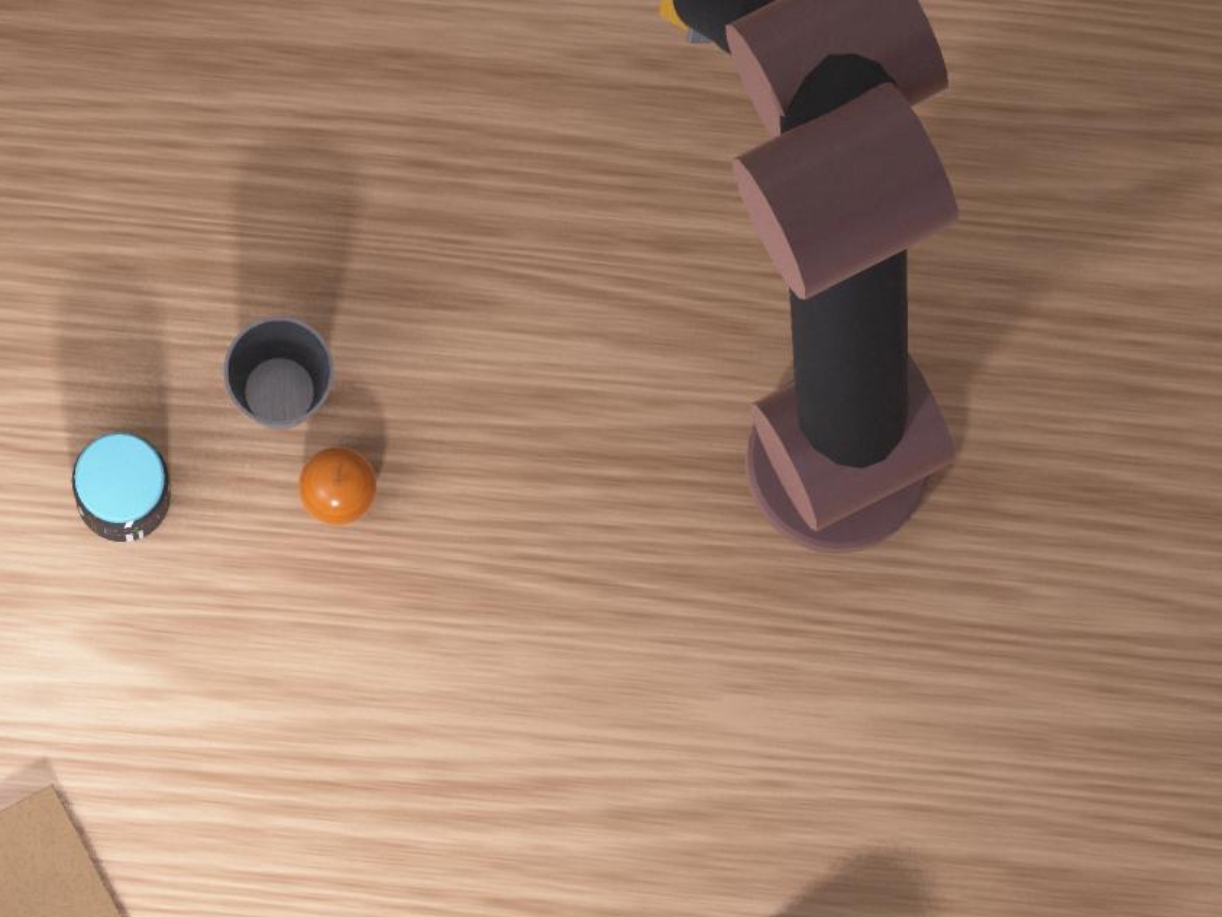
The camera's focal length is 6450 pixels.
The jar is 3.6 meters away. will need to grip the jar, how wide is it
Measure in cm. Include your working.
Distance from the camera = 360.0 cm, as given
Edge pixels: (73, 487), (168, 487)
Apparent size = 168 - 73 = 95 px
Real size = distance from the camera · apparent size / focal length = 360.0 · 95 / 6450 = 5.3 cm
